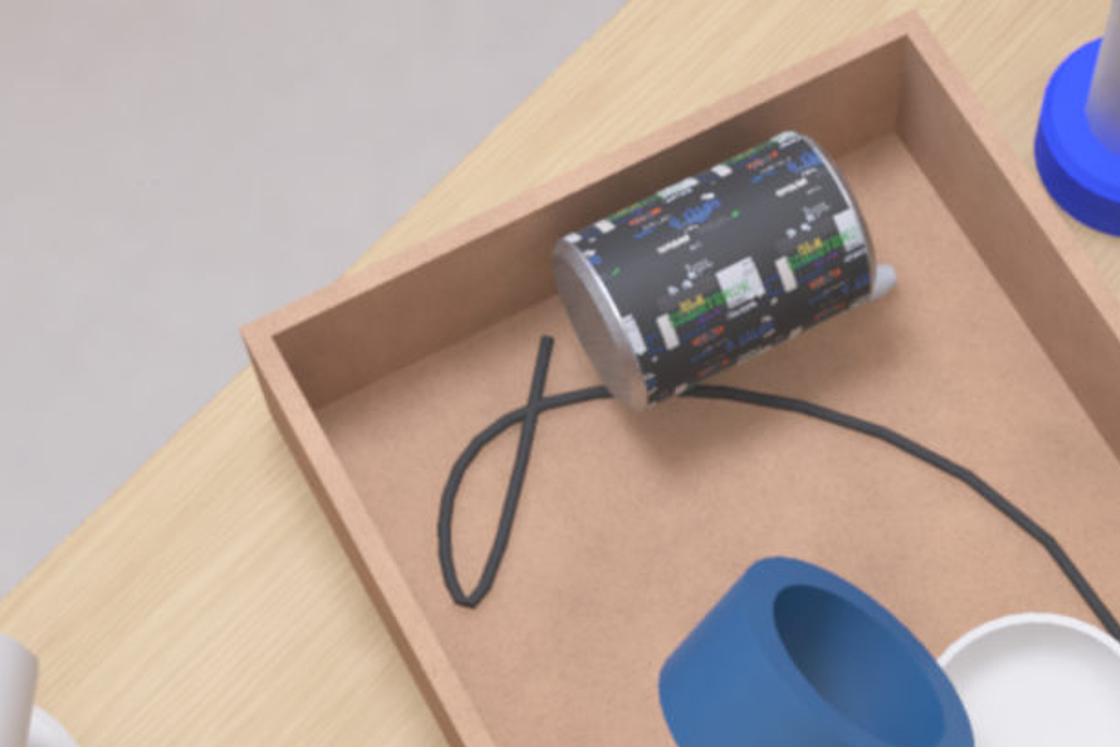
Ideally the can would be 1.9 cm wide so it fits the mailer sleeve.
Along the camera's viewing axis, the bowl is 92.3 cm out.
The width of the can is 7.2 cm.
